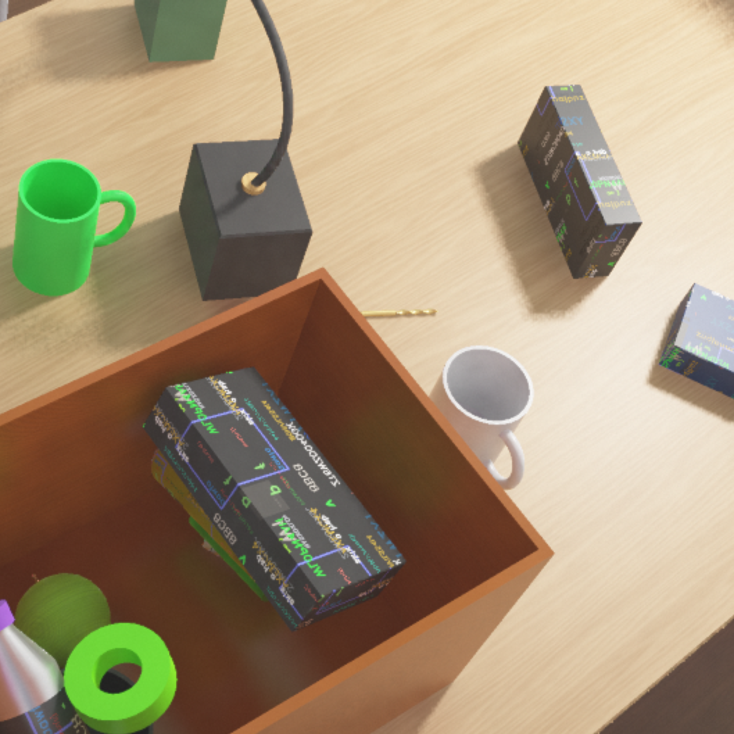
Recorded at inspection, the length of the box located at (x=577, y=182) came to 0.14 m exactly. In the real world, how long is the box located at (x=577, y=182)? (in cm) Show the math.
Actual span ~ 14.0 cm (as stated)
No estimate is needed, so the answer is 14.0 cm.
